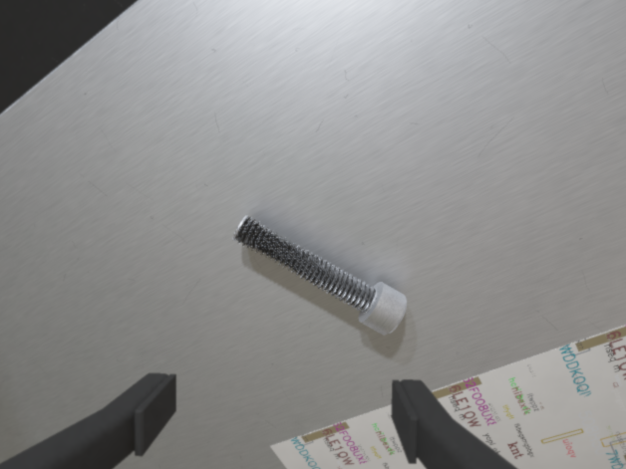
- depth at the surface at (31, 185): 270 millimetres.
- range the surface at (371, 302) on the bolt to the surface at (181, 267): 144 millimetres.
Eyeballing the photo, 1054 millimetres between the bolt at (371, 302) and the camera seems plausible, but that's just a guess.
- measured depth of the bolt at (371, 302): 241 millimetres.
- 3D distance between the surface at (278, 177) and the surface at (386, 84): 88 millimetres.
